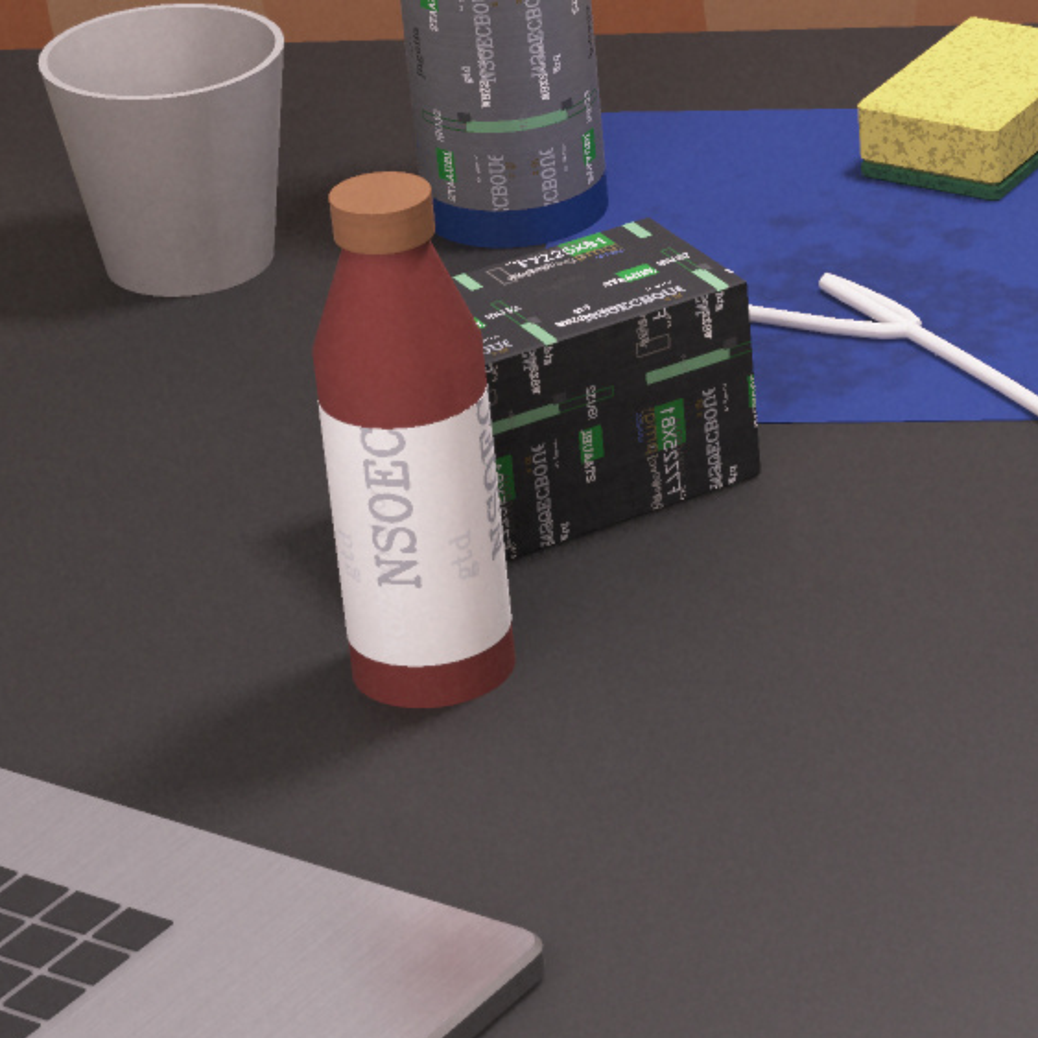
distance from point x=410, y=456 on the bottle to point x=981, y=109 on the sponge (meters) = 0.41
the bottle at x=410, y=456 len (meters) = 0.17
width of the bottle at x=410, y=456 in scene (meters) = 0.05
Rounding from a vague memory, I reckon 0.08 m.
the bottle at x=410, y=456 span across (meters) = 0.05
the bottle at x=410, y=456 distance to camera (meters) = 1.43
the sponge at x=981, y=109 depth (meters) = 1.78
